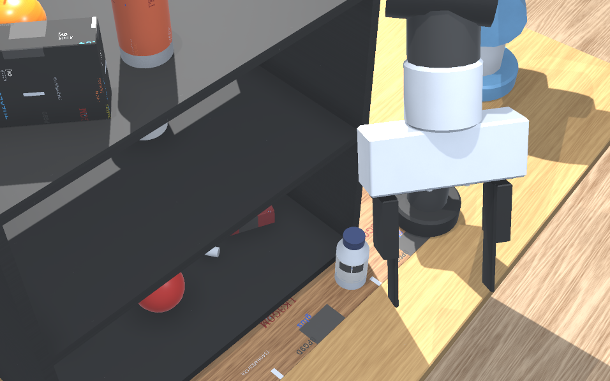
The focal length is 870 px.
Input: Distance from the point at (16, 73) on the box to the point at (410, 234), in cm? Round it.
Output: 71
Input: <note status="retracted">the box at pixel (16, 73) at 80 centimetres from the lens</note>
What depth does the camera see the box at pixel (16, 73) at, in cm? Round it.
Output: 74
